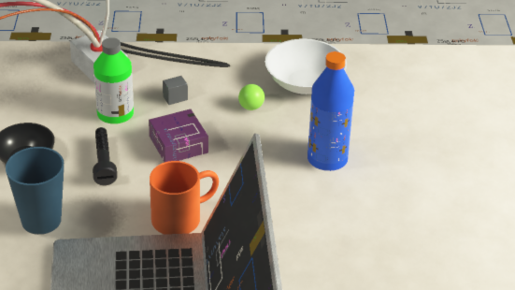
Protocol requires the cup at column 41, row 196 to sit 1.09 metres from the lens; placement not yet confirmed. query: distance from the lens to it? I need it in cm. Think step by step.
Physical size ~ 12.8 cm
Edge pixels: (35, 147), (35, 233)
Apparent size = 233 - 147 = 86 px
Focal length ~ 1130 px
Depth = focal length * physical size / apparent size = 1130 * 12.8 / 86 = 168.2 cm
